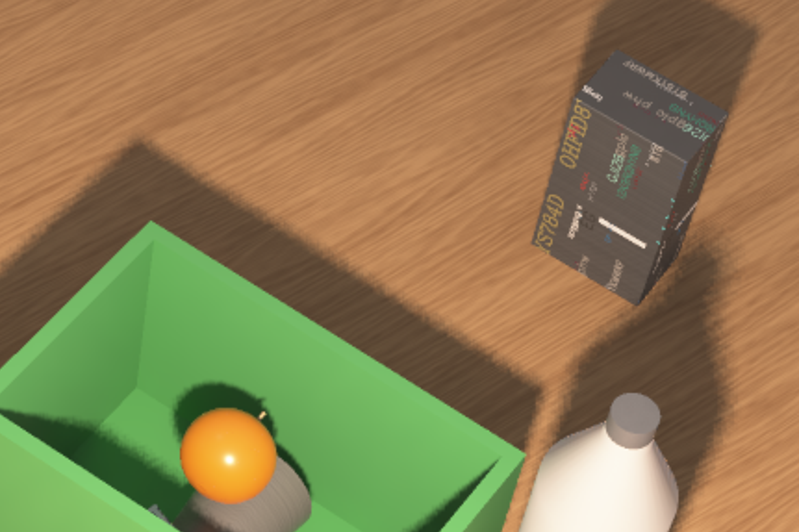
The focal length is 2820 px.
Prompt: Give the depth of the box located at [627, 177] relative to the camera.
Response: 2.03 m

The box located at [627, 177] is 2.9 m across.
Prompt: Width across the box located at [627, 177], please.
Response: It looks closer to 0.11 m, so I'd double-check that 2.9 m.

